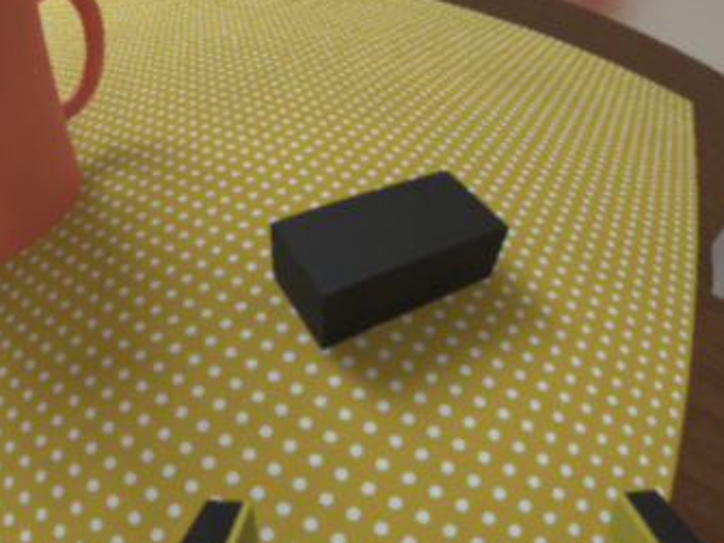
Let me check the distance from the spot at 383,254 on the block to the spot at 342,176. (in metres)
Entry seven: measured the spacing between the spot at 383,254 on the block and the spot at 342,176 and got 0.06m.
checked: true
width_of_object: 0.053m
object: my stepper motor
0.06m
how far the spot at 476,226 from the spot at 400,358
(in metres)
0.04m
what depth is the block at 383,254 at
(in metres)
0.11m
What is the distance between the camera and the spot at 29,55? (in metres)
0.11m
